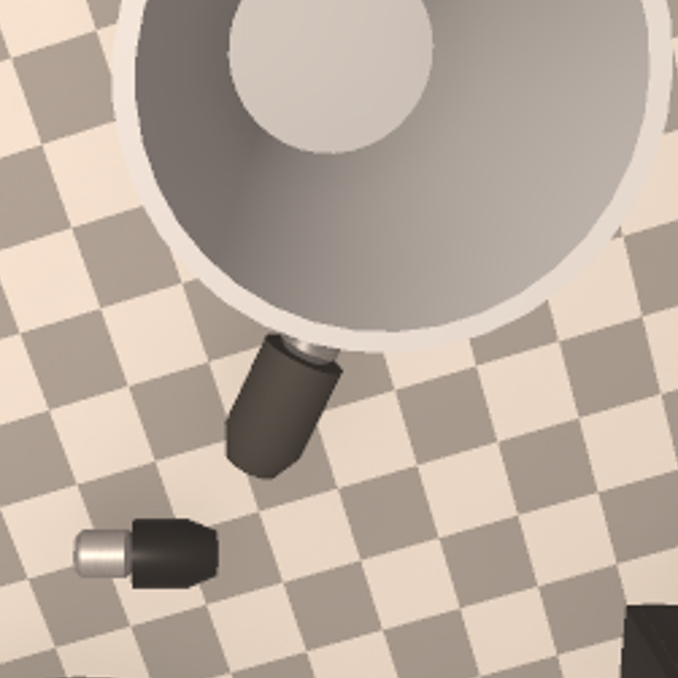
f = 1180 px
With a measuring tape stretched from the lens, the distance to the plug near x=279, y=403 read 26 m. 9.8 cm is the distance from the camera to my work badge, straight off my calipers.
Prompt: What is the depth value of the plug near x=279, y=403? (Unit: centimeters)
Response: It looks closer to 26.4 cm, so I'd double-check that 26 m.

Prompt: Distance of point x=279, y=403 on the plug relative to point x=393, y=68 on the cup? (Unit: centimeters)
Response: They're about 7.8 cm apart.

